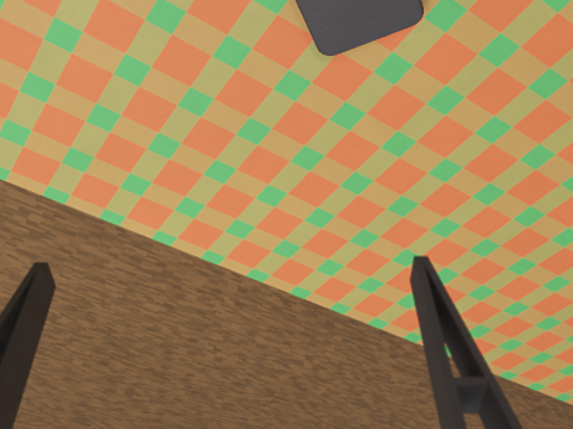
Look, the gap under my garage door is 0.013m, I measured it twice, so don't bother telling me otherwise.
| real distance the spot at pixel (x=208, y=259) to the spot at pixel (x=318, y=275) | 0.104m |
